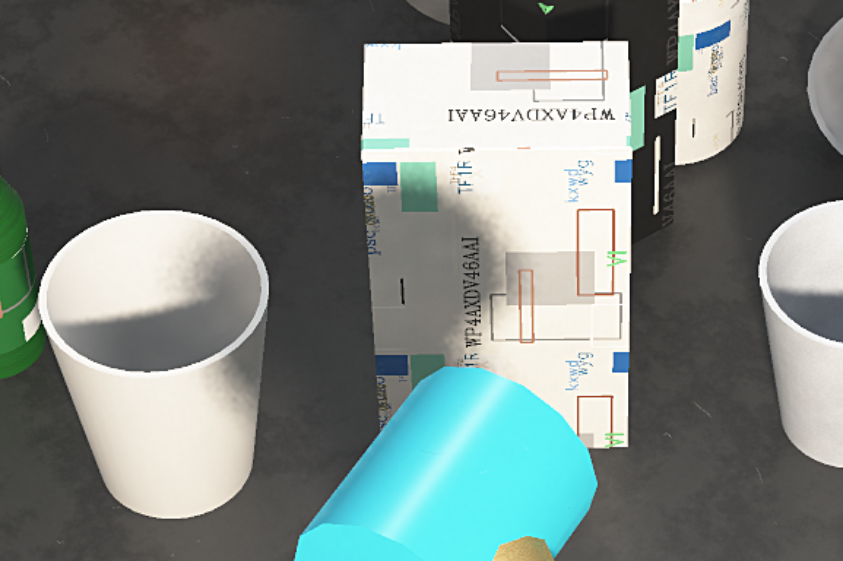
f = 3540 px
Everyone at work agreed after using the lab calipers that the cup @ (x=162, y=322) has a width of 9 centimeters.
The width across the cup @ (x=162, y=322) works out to 9 centimeters.
